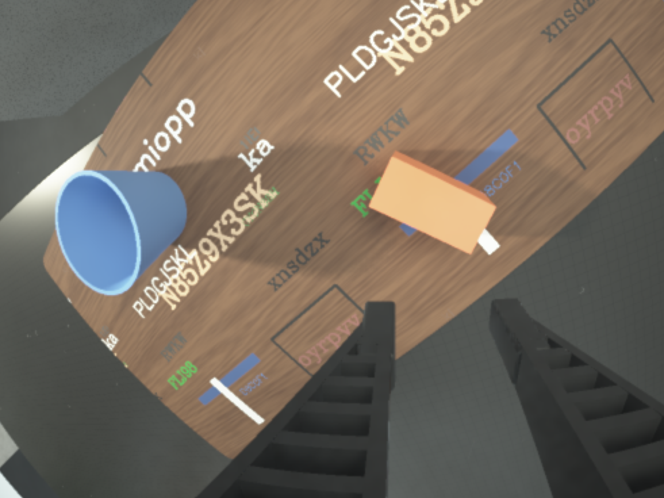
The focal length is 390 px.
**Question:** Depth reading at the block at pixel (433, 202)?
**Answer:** Estimated at 22 cm.

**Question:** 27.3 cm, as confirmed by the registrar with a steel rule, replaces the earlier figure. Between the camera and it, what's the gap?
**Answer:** According to the information above, 27.3 cm.

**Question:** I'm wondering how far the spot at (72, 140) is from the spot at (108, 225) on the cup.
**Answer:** Straight line: 126.3 cm.

